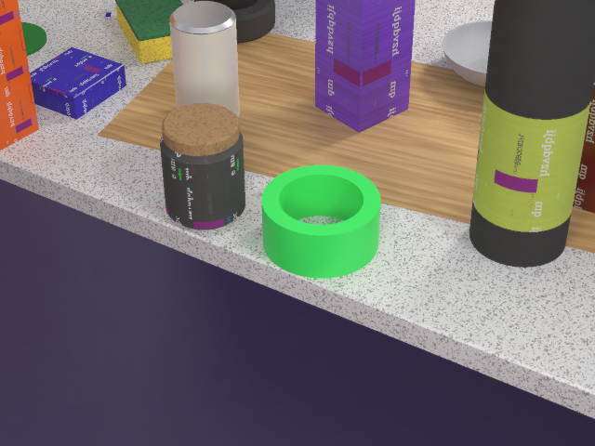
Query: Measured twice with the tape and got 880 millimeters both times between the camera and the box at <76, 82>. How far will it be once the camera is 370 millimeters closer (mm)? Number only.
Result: 510
